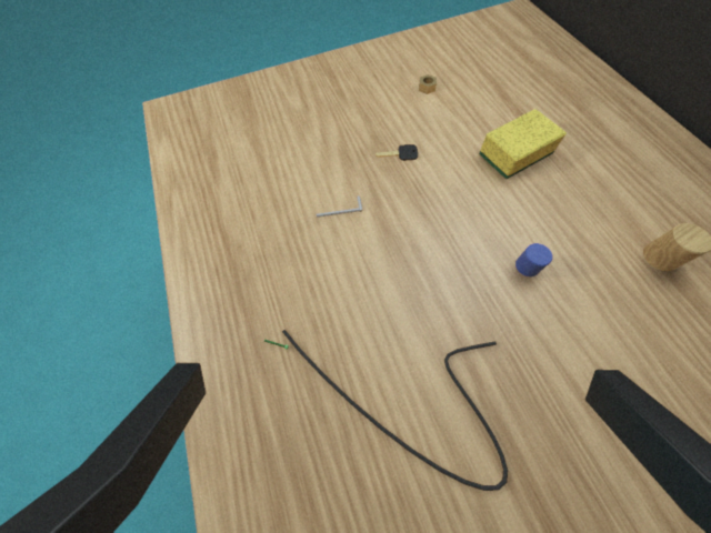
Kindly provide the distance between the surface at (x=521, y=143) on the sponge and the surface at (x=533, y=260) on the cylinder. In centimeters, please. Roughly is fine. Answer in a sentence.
The direct distance between the surface at (x=521, y=143) on the sponge and the surface at (x=533, y=260) on the cylinder works out to 16 centimeters.
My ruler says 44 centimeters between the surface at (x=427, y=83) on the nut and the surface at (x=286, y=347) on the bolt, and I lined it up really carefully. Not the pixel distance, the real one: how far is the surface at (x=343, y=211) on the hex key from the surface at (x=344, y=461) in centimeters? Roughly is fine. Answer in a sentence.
In the real scene, the surface at (x=343, y=211) on the hex key and the surface at (x=344, y=461) are separated by 27 centimeters, point to point.
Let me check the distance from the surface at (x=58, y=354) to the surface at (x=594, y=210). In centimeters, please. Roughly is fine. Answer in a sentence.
The Euclidean distance from the surface at (x=58, y=354) to the surface at (x=594, y=210) measures 145 centimeters.
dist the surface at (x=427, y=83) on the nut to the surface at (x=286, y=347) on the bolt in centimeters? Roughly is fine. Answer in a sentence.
The 3D distance between the surface at (x=427, y=83) on the nut and the surface at (x=286, y=347) on the bolt comes to 44 centimeters.
